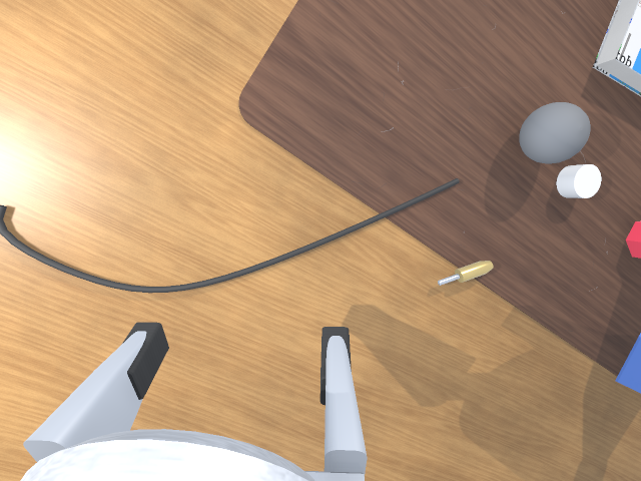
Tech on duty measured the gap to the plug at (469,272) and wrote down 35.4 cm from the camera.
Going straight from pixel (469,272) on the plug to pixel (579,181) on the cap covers 15.1 cm.
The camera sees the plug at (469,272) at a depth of 35.4 cm.
